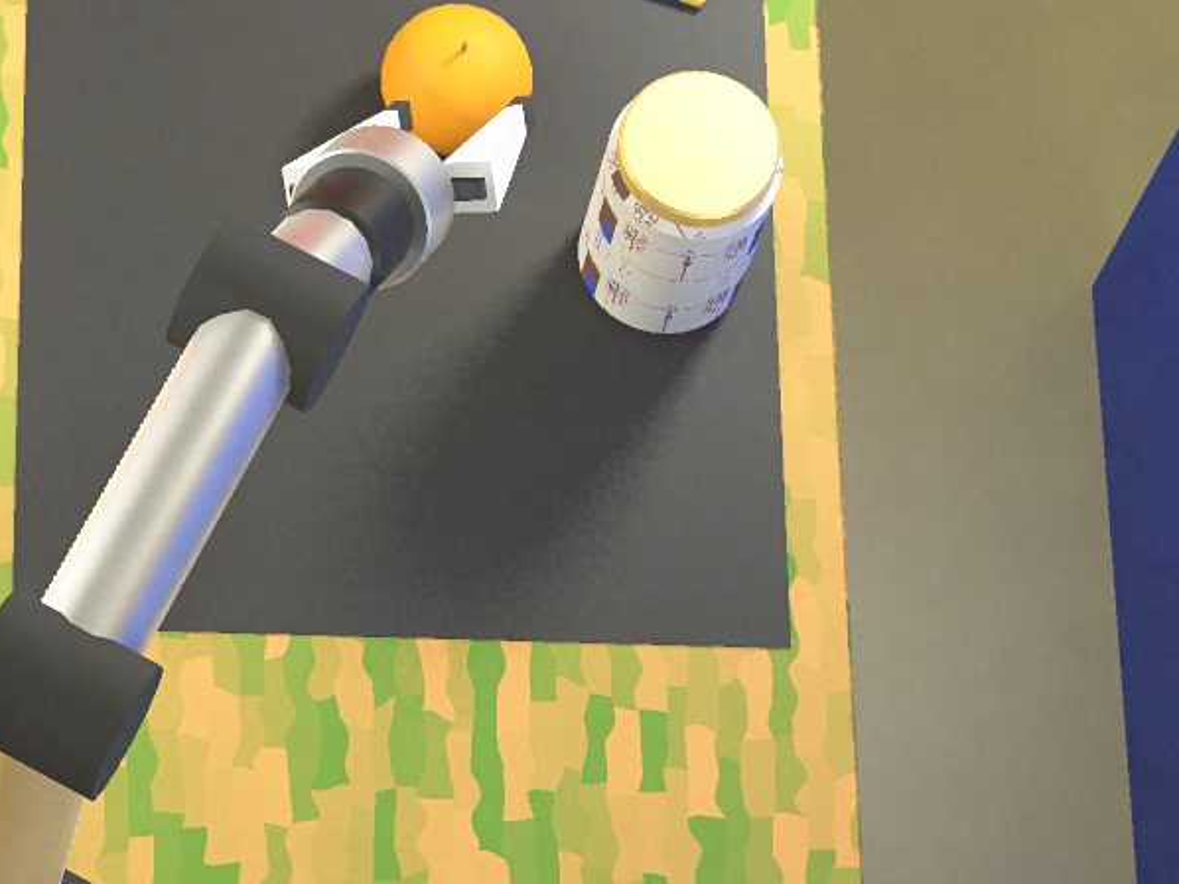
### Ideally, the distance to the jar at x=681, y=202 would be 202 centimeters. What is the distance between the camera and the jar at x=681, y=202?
Looks like 249 centimeters.

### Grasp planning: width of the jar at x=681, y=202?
About 8 centimeters.

